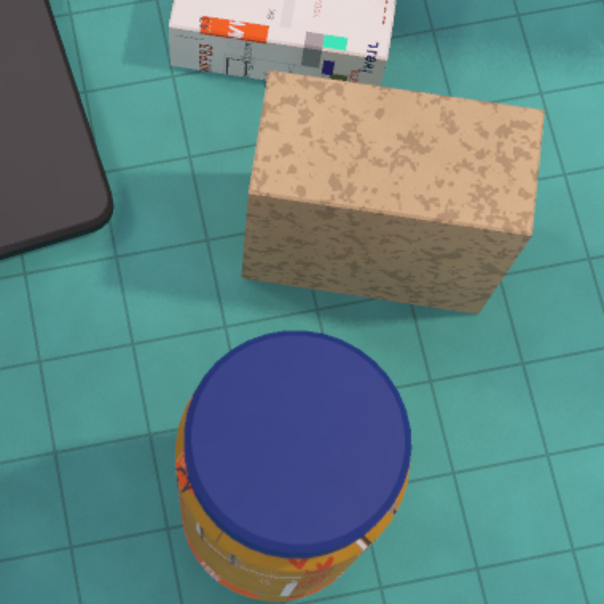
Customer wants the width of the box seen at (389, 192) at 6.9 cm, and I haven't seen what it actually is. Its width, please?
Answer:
8.3 cm.
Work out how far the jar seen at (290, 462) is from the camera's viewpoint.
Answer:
31.4 cm.
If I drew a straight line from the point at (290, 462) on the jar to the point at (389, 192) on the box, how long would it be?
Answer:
10.2 cm.
